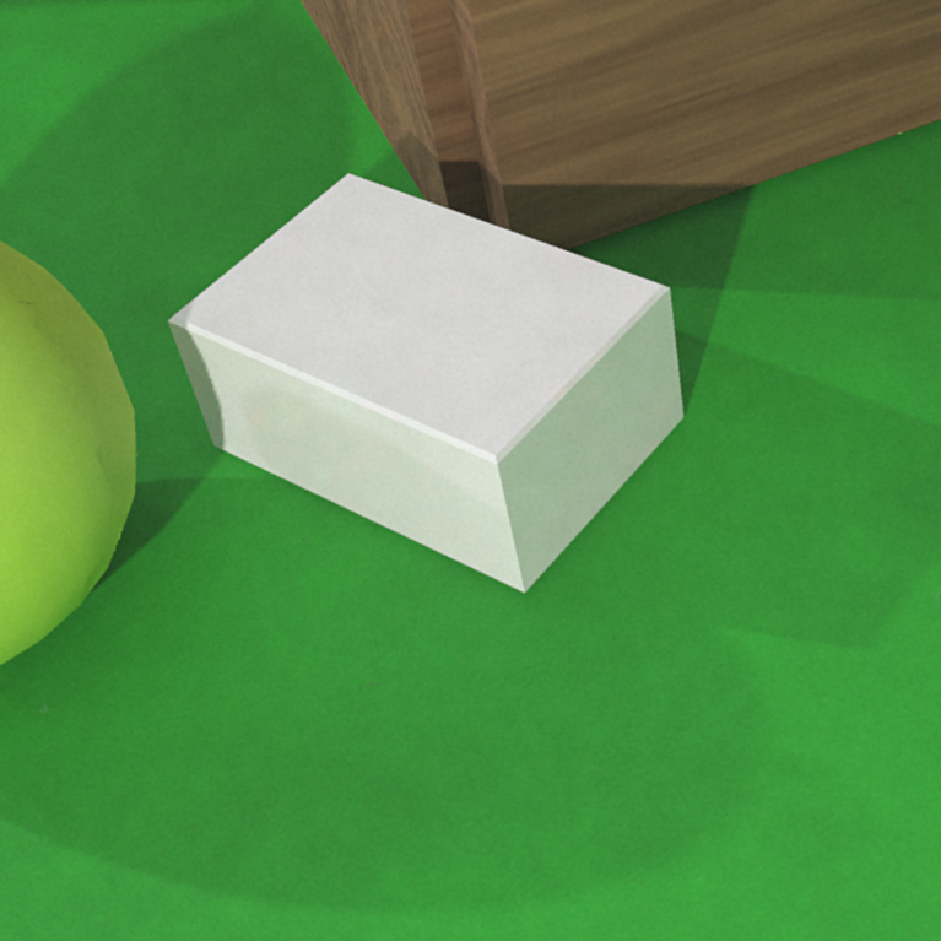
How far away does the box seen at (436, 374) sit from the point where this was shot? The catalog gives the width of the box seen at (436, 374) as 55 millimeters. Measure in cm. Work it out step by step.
True span = 5.5 cm, as given
Endpoints: (357, 513), (493, 226)
Span in pixels = √((493 - 357)² + (513 - 226)²) = 318 px
Focal length ≈ 1760 px
Depth = focal length × true span / span in pixels = 1760 × 5.5 / 318 = 30.4 cm
